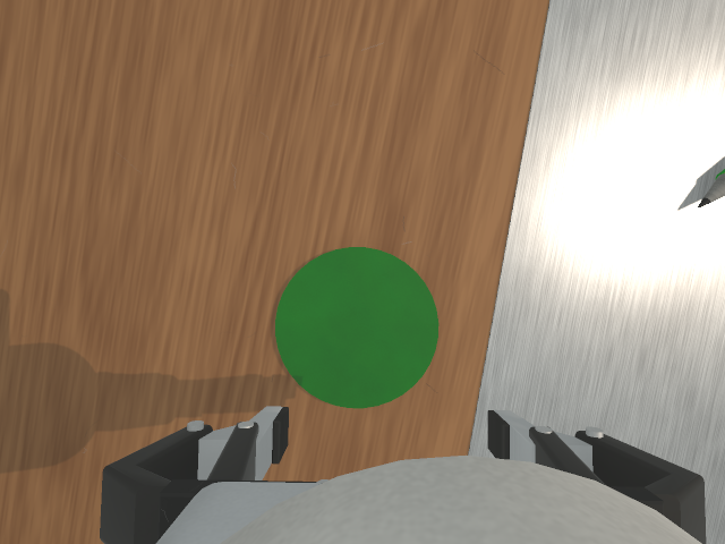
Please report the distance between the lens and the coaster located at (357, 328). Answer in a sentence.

Seen from the camera, the coaster located at (357, 328) lies at a depth of 22.8 cm.

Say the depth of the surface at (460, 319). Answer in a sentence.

The distance between the lens and the surface at (460, 319) is 23.2 cm.

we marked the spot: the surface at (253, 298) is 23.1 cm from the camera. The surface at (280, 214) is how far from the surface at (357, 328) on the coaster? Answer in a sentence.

Taking depth into account, the surface at (357, 328) on the coaster and the surface at (280, 214) are 8.6 cm apart.

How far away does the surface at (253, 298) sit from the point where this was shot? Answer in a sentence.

The camera depth at the surface at (253, 298) is 23.1 cm.

